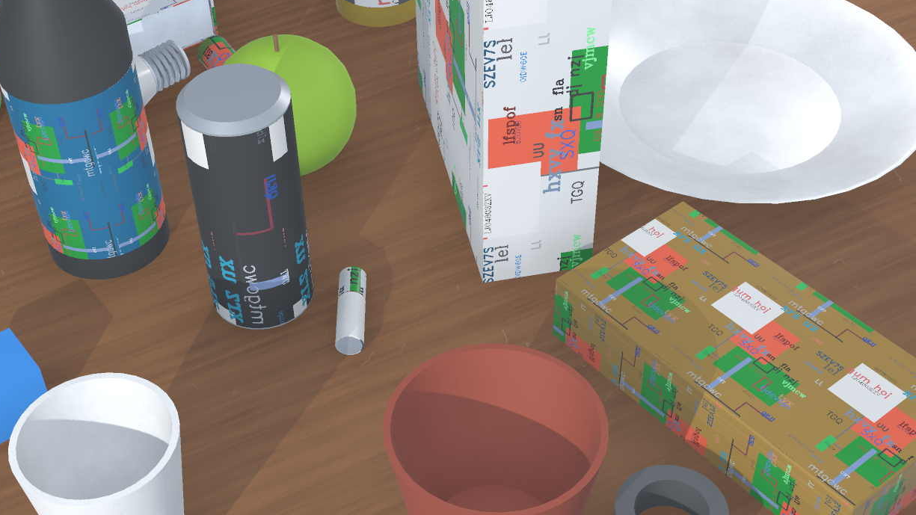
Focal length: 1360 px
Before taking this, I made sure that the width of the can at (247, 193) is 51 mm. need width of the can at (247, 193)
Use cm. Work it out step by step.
Actual span ≈ 5.1 cm, as given
There's nothing to calculate: the width is 5.1 cm.
